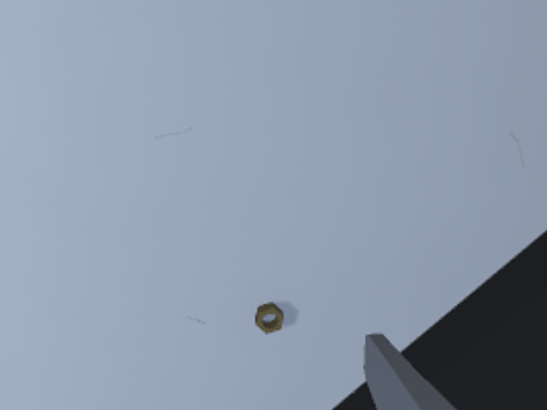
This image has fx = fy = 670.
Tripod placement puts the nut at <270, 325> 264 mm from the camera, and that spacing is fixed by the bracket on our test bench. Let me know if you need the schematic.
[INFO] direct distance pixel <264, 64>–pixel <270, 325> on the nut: 100 mm.
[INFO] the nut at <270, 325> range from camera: 264 mm.
